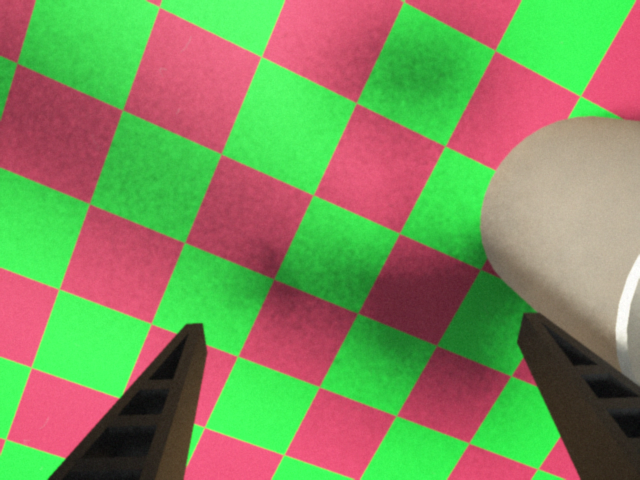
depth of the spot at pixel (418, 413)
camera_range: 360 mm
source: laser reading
360 mm.
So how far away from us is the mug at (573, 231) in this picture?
221 mm.
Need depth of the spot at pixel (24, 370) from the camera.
333 mm.
